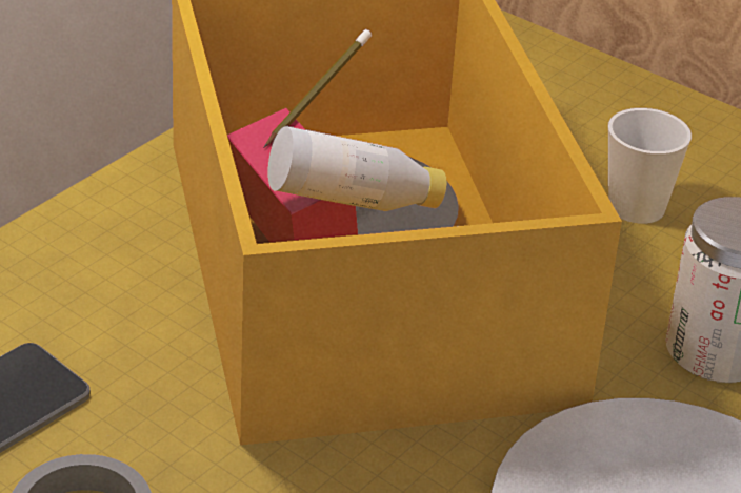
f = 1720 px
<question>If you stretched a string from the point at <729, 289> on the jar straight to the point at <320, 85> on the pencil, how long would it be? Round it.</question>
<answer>Around 0.4 metres</answer>
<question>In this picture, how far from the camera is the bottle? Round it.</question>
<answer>Around 1.3 metres</answer>
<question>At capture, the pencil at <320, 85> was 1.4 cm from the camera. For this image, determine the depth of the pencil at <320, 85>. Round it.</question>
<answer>About 1.4 metres, going by the photo. Is 1.4 cm a typo?</answer>
